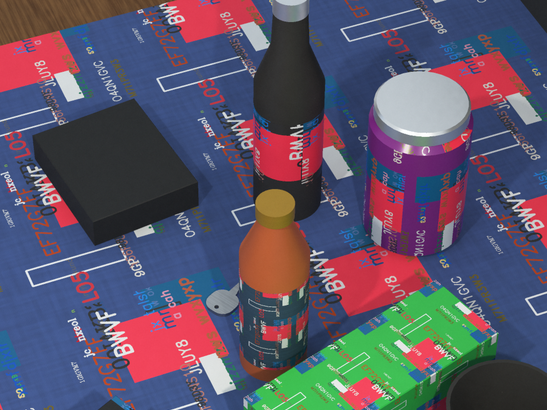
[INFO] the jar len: 0.16 metres
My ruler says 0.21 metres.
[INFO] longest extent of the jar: 0.21 metres
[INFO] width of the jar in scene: 0.11 metres
